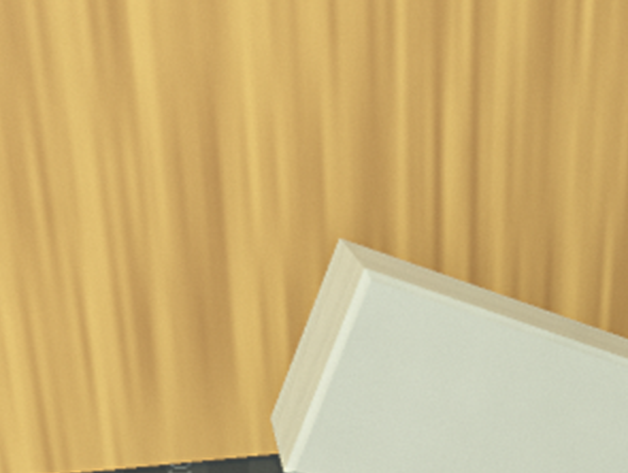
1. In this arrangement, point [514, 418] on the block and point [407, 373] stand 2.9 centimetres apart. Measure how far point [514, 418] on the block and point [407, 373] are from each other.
2.9 centimetres.
